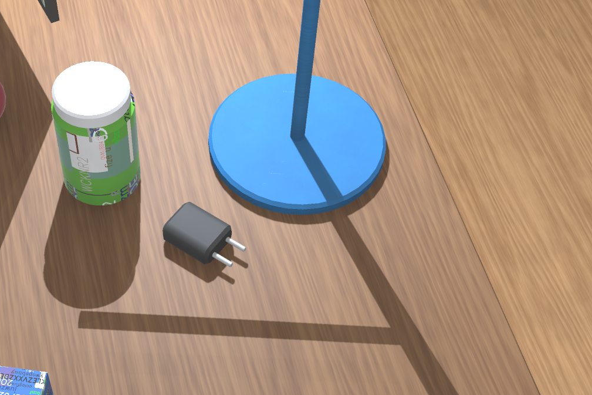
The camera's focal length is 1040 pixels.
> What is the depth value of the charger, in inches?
33.9 inches
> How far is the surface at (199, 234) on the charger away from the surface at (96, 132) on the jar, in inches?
4.7 inches
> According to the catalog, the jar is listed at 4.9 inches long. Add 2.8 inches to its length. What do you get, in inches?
7.7 inches
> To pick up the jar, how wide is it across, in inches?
2.5 inches
